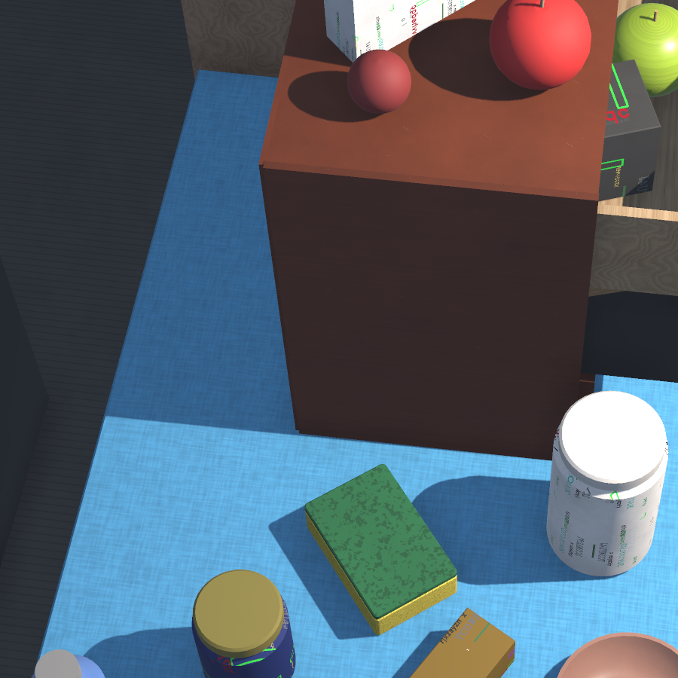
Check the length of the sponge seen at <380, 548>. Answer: 0.12 m
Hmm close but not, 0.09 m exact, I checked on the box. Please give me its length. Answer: 0.09 m
